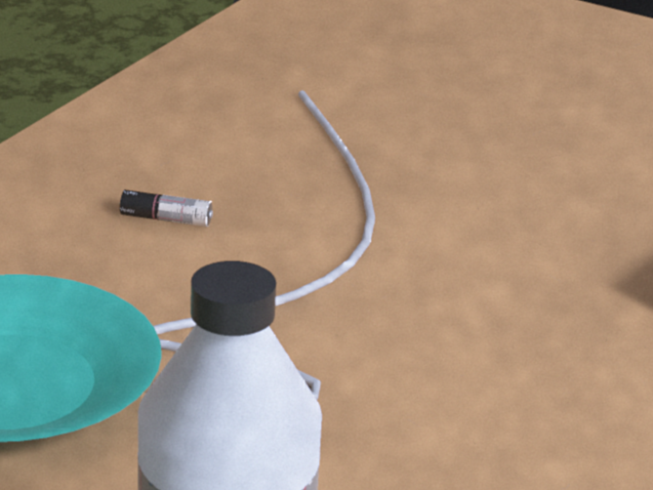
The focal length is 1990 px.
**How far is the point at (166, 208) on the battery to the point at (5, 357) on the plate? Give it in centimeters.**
16.3 cm

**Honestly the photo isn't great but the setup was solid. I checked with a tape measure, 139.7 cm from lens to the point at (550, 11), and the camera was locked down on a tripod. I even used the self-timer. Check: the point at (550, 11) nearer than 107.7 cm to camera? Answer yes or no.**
no

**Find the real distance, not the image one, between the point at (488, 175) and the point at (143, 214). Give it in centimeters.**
21.1 cm

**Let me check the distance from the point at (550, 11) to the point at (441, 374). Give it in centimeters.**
47.9 cm

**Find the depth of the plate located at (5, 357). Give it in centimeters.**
97.3 cm

